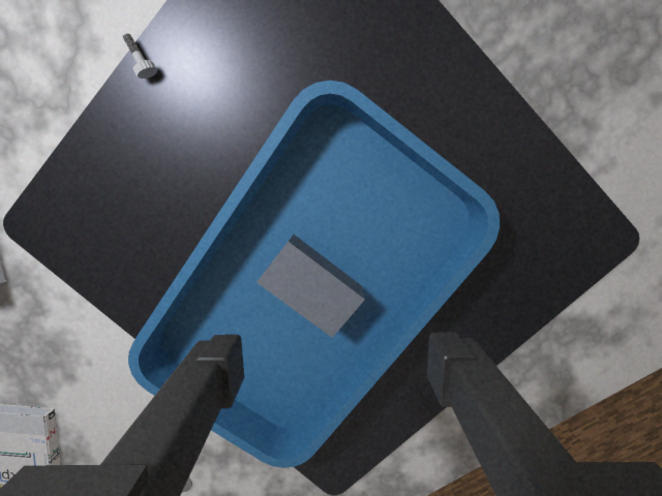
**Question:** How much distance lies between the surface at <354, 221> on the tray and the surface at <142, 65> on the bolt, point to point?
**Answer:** 18.3 cm

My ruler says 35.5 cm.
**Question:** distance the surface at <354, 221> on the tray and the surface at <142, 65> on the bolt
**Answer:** 35.5 cm

